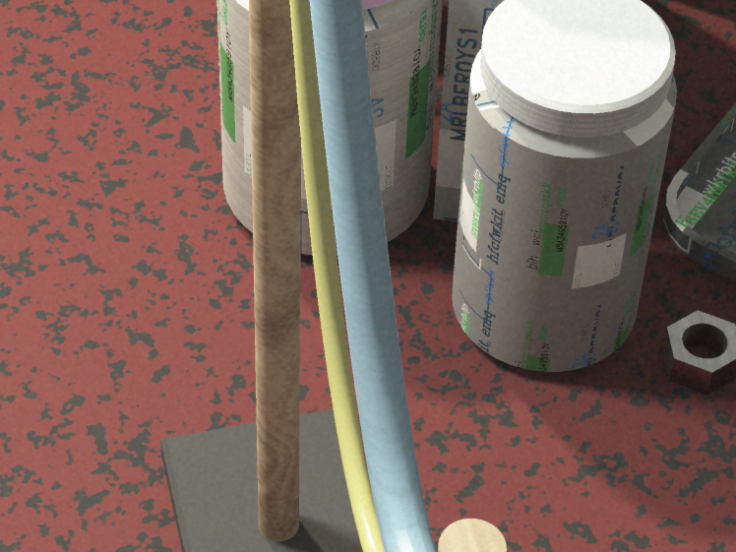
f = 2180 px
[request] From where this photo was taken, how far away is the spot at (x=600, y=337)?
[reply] 796 mm.
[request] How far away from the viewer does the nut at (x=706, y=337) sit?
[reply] 816 mm.
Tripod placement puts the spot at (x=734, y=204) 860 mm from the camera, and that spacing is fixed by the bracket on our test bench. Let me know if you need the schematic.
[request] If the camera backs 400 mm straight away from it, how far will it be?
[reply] 1260 mm.
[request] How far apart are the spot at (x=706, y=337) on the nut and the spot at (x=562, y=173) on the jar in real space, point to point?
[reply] 125 mm.
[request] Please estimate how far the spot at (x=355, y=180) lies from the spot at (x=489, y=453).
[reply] 313 mm.
